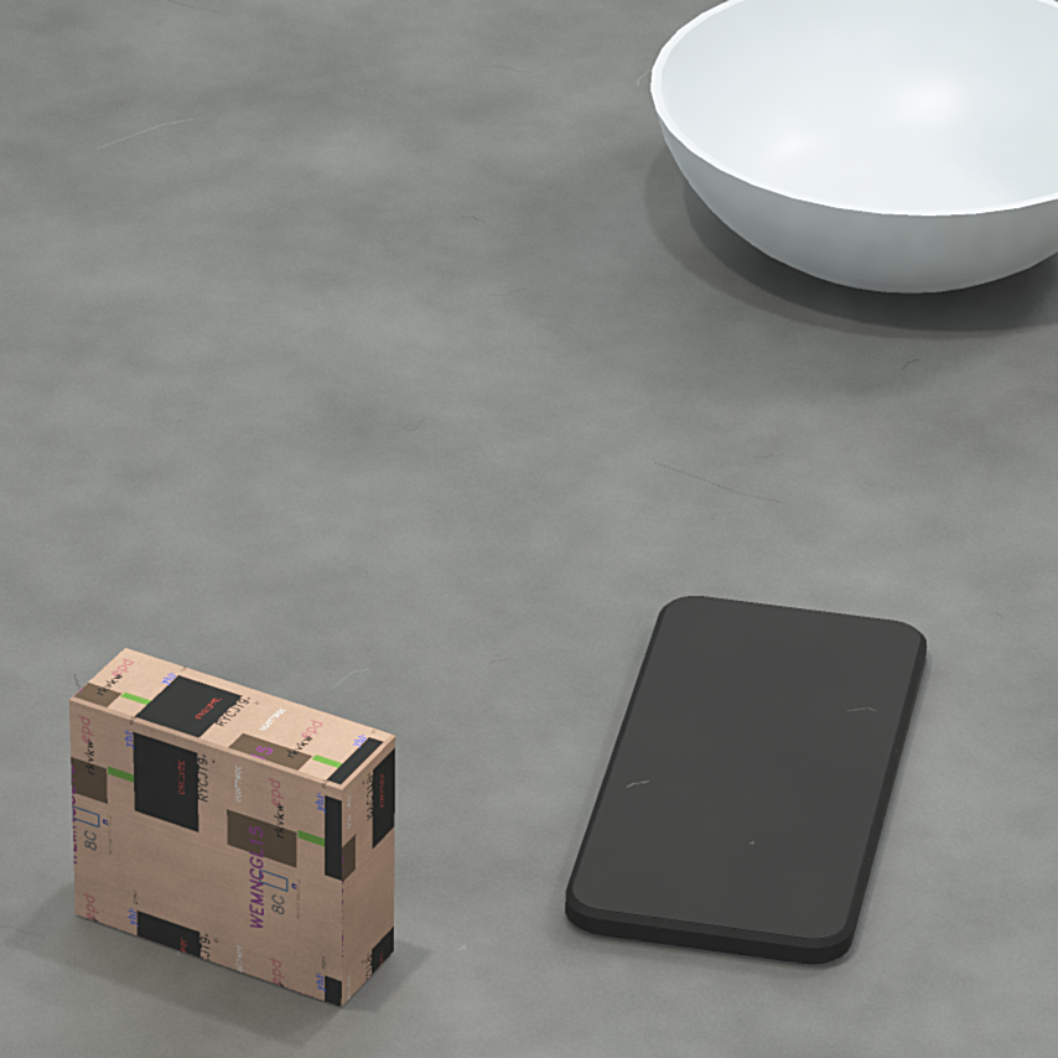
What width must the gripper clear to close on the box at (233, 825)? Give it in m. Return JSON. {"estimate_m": 0.09}
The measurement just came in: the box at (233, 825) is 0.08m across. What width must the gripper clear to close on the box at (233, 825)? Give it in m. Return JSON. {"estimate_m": 0.08}
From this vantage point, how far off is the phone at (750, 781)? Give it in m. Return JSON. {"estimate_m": 1.42}
